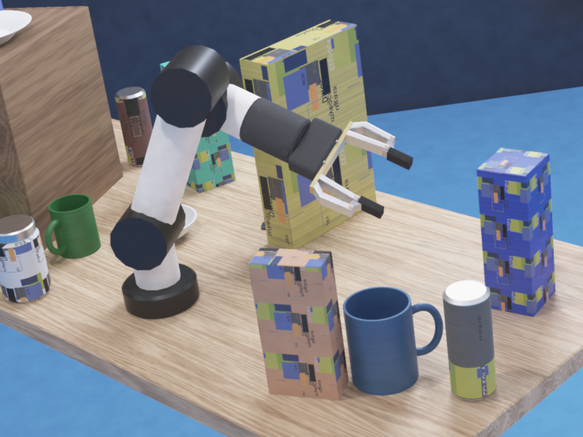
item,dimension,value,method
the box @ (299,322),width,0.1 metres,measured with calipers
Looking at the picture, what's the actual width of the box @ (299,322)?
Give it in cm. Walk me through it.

Physical size ≈ 10.0 cm, as given
Answer: 10.0 cm
